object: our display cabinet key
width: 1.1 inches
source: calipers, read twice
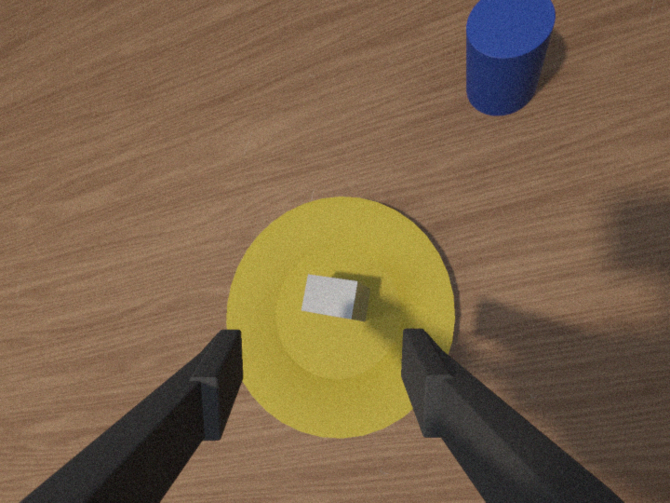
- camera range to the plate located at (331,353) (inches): 11.5
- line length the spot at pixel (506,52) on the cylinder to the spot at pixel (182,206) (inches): 10.9
